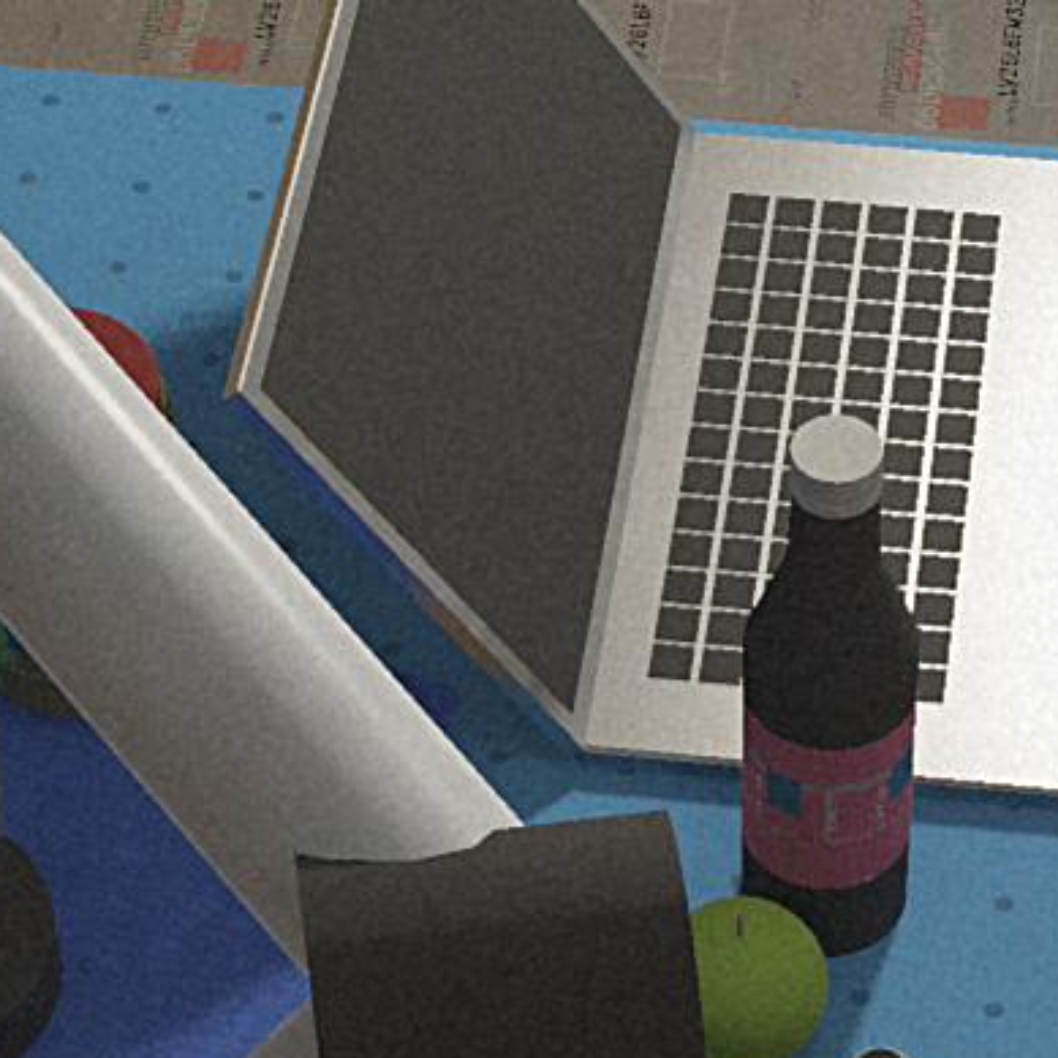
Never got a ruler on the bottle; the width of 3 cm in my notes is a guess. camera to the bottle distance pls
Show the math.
Real size ≈ 5.8 cm
Edges: (743, 686), (915, 686)
Size in pixels = 915 − 743 = 172 px
Focal length ≈ 4500 px
Depth = focal length × real size / size in pixels = 4500 × 5.8 / 172 = 151.7 cm
